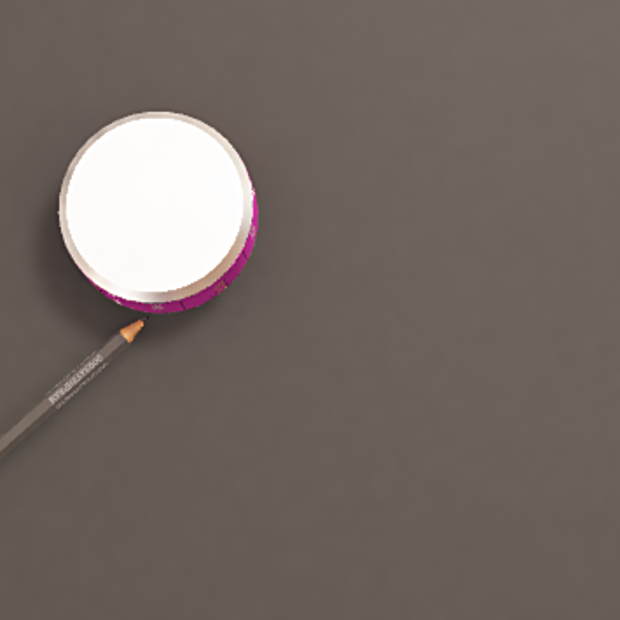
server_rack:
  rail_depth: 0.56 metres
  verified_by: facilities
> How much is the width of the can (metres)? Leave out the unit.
0.08
